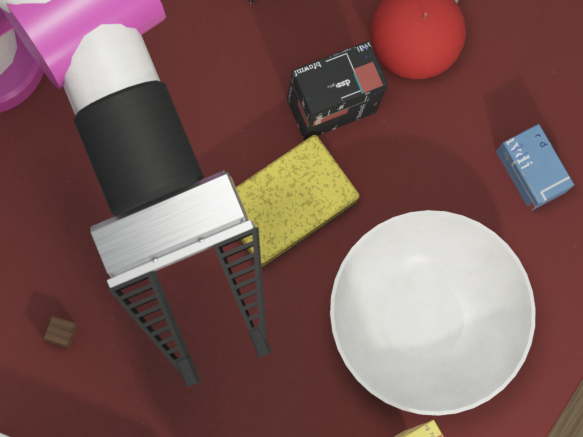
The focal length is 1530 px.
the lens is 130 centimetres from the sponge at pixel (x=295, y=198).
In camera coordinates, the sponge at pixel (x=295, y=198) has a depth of 130 centimetres.
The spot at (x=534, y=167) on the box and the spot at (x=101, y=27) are 45 centimetres apart.
